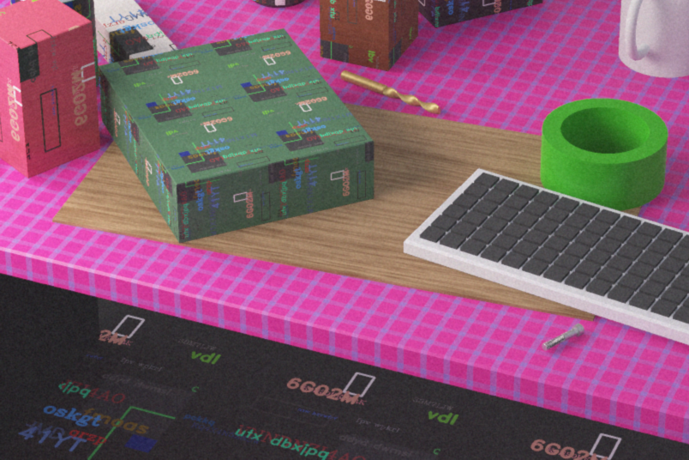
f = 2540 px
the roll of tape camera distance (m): 2.22
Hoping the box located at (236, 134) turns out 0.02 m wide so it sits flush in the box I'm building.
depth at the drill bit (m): 2.31
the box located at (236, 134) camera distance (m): 2.14
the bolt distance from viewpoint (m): 1.99
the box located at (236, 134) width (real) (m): 0.2
